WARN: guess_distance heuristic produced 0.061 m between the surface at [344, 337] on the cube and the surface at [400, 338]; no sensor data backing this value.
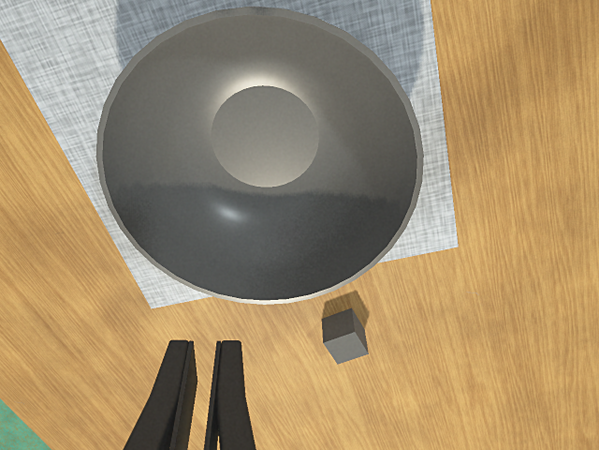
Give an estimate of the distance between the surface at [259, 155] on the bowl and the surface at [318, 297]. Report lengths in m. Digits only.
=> 0.121
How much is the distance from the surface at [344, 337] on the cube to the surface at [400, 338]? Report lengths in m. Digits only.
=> 0.058
